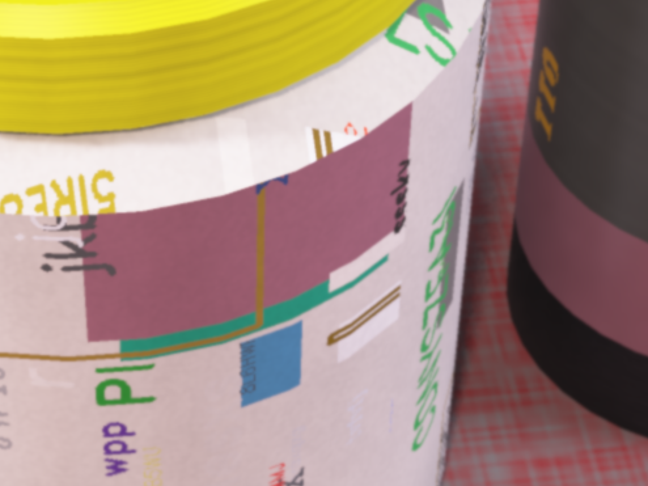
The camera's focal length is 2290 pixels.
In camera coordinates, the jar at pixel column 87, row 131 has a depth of 8 inches.
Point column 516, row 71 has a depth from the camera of 13.8 inches.
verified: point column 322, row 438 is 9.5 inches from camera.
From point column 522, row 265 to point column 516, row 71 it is 2.1 inches.
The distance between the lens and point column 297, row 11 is 8 inches.
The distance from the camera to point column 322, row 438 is 9.5 inches.
